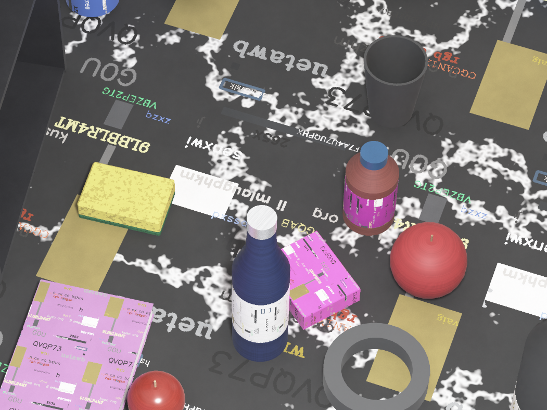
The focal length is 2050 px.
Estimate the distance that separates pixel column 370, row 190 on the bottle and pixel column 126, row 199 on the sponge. Roughly 0.28 meters
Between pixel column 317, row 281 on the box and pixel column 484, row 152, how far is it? Roughly 0.28 meters
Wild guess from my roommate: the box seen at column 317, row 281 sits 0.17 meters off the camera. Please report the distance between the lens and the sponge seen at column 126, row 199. Roughly 2.27 meters
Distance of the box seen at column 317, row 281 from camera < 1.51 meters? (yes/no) No
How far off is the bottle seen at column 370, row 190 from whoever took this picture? Roughly 2.21 meters
